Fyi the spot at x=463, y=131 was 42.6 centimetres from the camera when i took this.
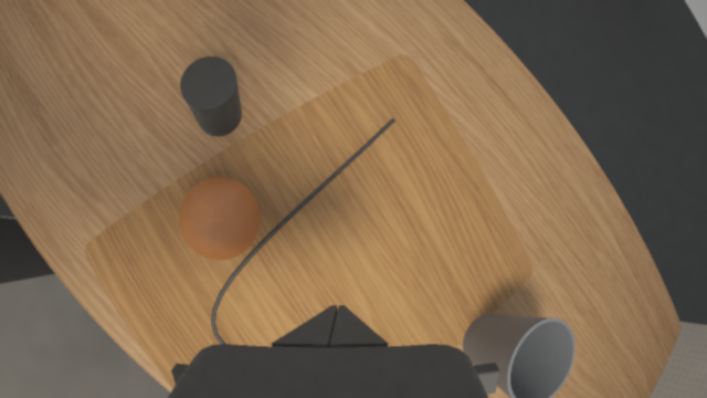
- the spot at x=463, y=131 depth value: 42.6 centimetres
